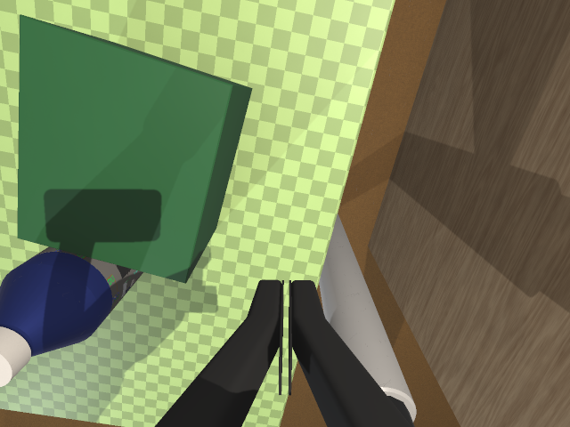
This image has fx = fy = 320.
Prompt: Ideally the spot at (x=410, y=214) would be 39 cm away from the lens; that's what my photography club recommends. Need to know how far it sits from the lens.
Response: around 85.6 cm

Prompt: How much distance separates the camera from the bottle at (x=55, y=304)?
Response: around 18.9 cm

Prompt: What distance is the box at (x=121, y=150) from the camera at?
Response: around 18.7 cm

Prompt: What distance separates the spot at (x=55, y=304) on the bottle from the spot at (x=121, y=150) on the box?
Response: around 10.1 cm

